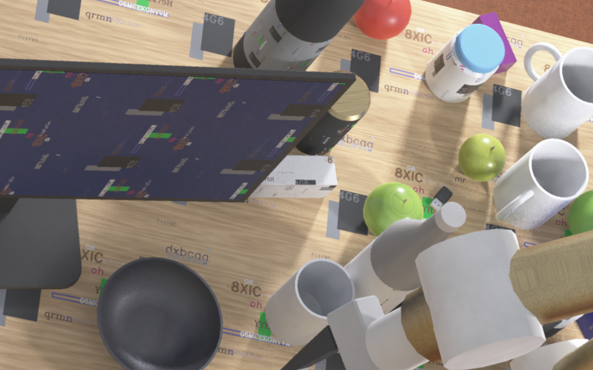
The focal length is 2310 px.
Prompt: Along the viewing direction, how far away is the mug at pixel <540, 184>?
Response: about 2.96 m

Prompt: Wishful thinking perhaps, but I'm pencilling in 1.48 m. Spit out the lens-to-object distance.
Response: about 2.96 m

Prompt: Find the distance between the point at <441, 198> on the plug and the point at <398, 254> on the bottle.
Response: about 0.29 m

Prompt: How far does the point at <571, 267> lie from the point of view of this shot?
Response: about 2.14 m

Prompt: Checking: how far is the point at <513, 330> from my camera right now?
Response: about 2.13 m

